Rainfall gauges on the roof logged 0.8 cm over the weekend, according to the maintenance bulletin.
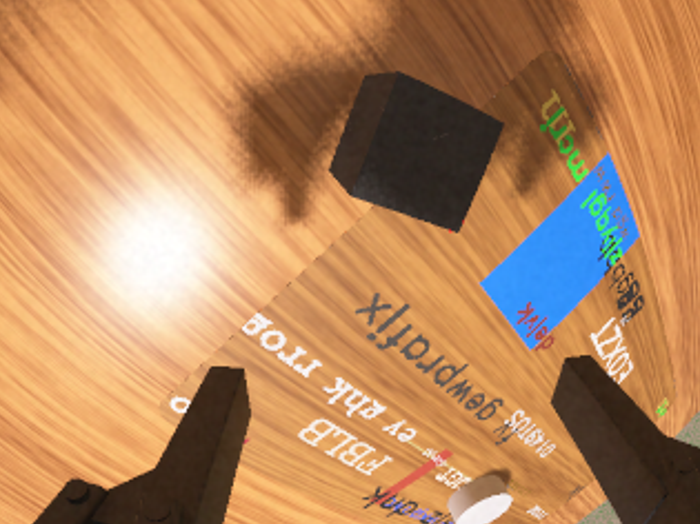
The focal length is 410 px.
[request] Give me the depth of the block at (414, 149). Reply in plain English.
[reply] Seen from the camera, the block at (414, 149) lies at a depth of 10.9 cm.
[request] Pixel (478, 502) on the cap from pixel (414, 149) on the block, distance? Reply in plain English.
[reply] The Euclidean distance from pixel (478, 502) on the cap to pixel (414, 149) on the block measures 23.6 cm.
